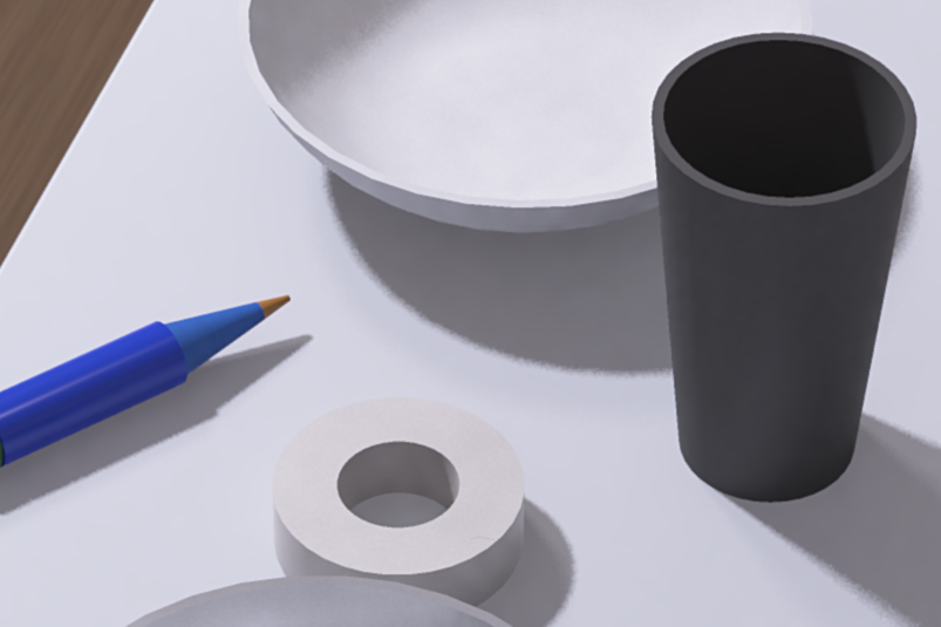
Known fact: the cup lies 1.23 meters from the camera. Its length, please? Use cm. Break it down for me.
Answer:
Distance from the camera: about 123.0 cm (as stated)
Endpoints: (712, 487), (801, 34)
Size in the image = sqrt((801 - 712)^2 + (487 - 34)^2) = 462 px
Focal length: about 5400 px
Real size = distance from the camera * size in the image / focal length = 123.0 * 462 / 5400 = 10.5 cm
